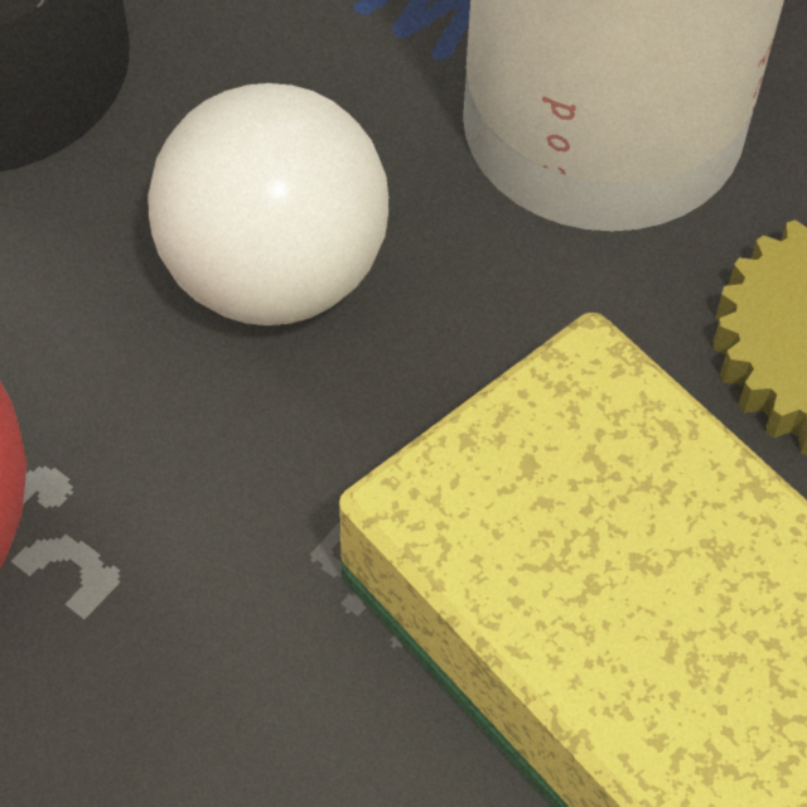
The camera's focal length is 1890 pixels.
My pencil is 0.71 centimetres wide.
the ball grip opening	4 centimetres.
